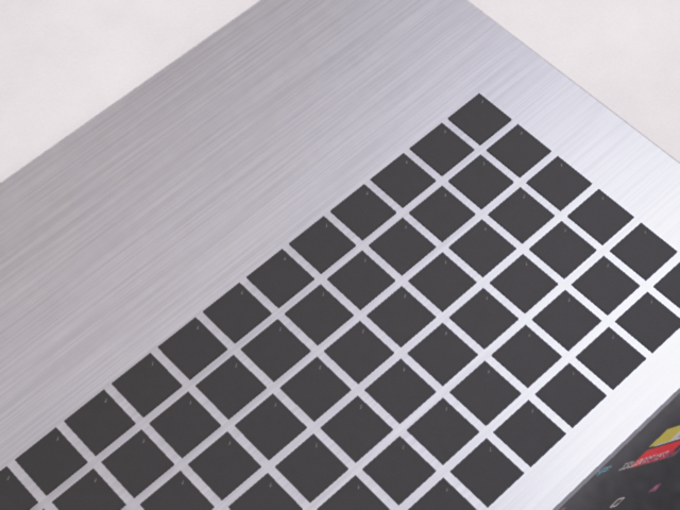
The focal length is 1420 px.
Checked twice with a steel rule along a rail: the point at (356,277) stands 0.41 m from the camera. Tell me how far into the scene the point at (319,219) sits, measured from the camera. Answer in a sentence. It's 0.421 m away.
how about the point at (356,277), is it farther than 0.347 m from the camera yes
